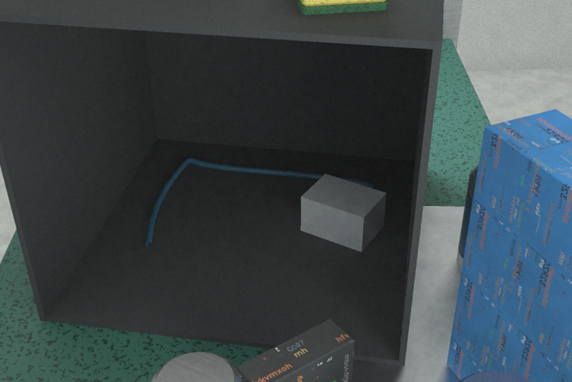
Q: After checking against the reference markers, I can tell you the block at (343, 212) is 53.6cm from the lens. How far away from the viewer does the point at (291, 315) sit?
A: 49cm
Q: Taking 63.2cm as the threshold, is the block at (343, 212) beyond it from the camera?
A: no
